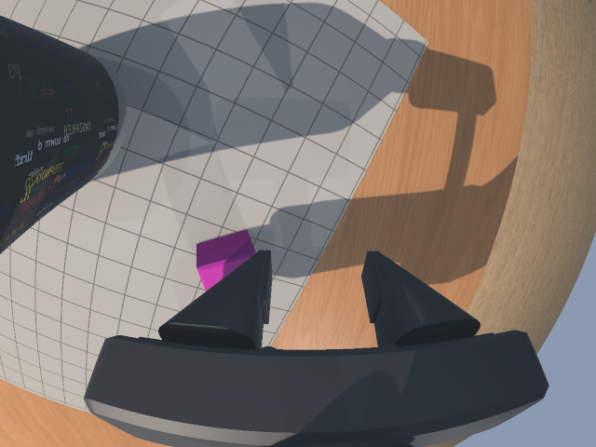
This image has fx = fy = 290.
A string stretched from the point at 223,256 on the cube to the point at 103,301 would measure 8.6 centimetres.
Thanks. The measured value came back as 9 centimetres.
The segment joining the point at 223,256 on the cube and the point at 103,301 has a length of 9 centimetres.
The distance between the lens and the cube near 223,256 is 13.6 centimetres.
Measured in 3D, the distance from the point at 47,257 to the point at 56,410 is 17.5 centimetres.
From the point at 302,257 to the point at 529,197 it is 212 centimetres.
